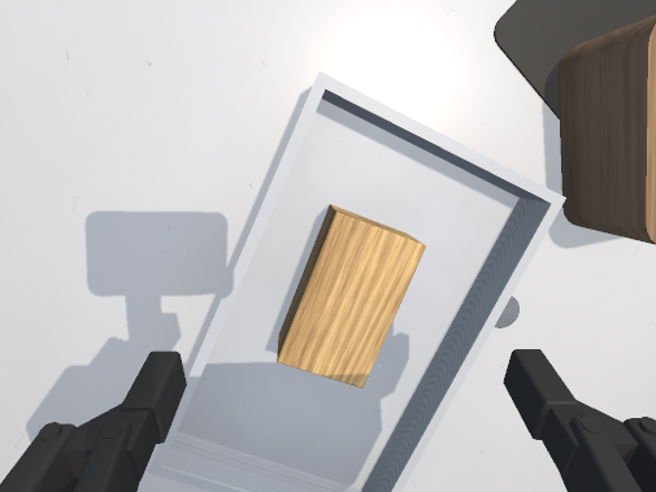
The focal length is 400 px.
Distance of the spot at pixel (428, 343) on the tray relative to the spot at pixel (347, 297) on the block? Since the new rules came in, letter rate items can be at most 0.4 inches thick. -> approx. 3 inches
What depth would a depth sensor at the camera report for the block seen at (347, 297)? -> approx. 7.6 inches
